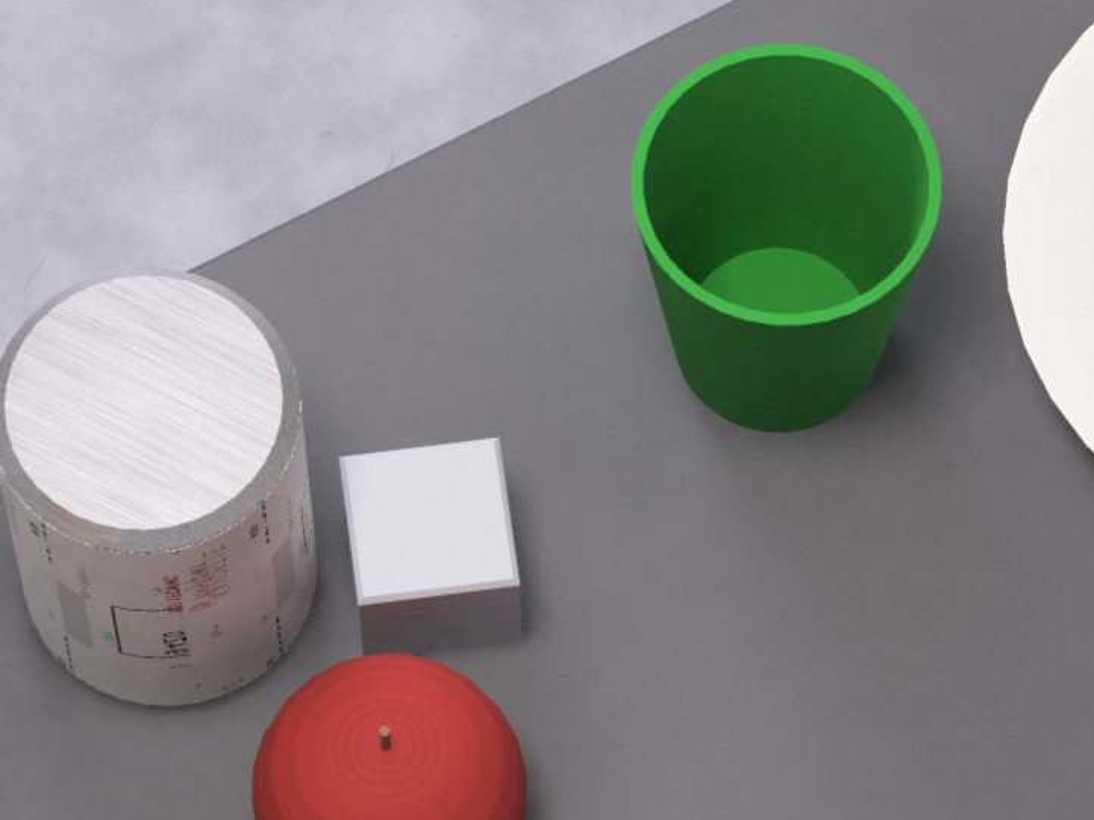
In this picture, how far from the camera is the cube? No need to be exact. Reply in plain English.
In camera coordinates, the cube has a depth of 1.7 m.

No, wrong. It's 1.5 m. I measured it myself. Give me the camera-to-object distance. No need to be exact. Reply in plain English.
The range from the camera to the cube is 1.5 m.

